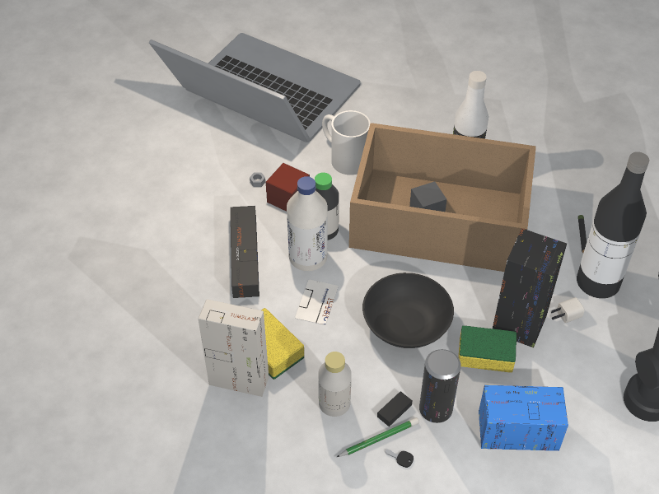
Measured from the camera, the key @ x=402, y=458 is 1.54 m away.
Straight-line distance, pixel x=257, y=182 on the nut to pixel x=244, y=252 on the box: 0.19 m.
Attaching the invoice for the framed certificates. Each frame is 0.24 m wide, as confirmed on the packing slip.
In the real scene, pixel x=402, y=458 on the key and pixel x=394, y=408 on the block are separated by 0.08 m, point to point.
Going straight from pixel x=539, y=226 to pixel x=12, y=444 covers 0.98 m.
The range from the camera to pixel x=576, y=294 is 1.75 m.
